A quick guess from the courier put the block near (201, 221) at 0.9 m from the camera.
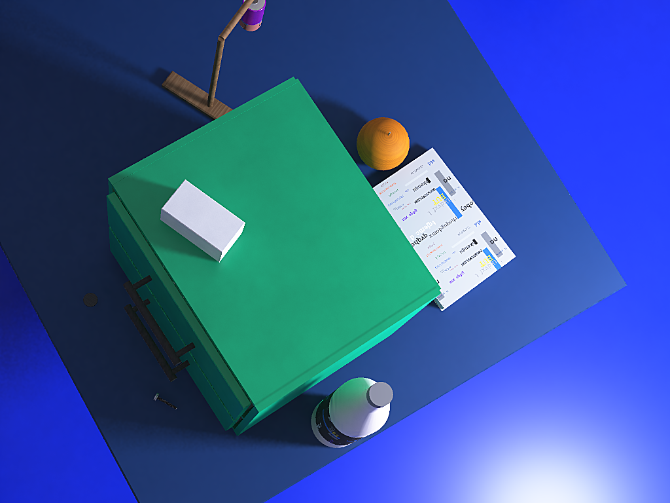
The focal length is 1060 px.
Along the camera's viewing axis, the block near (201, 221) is 1.3 m out.
